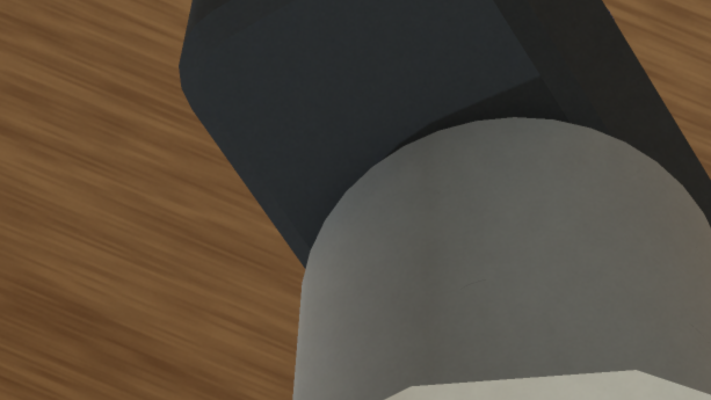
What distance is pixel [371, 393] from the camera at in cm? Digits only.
21.6

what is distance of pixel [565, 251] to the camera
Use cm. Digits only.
22.9

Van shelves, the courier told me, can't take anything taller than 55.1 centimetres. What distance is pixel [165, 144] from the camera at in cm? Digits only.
136

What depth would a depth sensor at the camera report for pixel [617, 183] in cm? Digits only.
24.6

